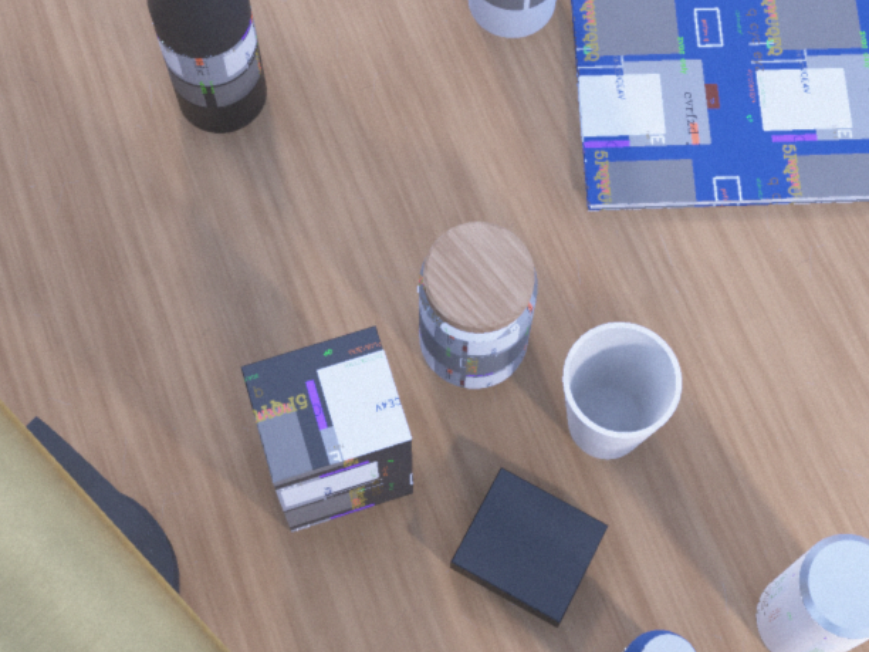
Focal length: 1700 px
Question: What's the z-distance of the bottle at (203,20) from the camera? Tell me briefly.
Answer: 99.2 cm from the camera.

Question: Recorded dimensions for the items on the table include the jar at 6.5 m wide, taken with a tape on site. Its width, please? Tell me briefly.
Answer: 6.5 m can't be right. It looks like about 6.5 cm.

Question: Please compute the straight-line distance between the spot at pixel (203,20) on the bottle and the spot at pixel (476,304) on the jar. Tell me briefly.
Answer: The distance is about 22.9 cm.

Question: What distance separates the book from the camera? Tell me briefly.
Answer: Somewhere near 113.1 cm.

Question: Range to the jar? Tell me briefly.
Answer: It's roughly 94.8 cm from the lens.

